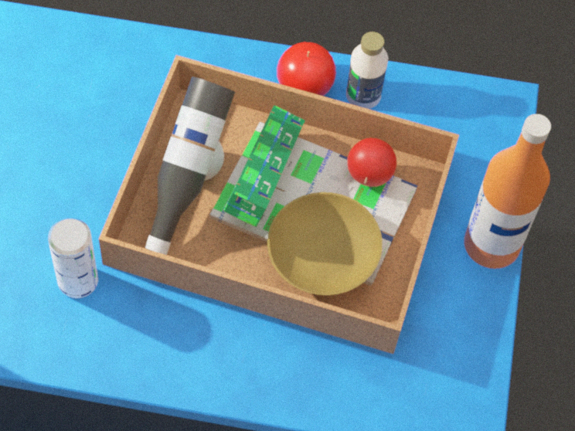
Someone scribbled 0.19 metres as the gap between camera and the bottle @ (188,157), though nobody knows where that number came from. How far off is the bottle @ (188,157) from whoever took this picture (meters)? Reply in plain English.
1.84 metres, roughly.
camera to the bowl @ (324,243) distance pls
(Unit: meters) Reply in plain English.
Roughly 1.9 metres from the viewpoint.
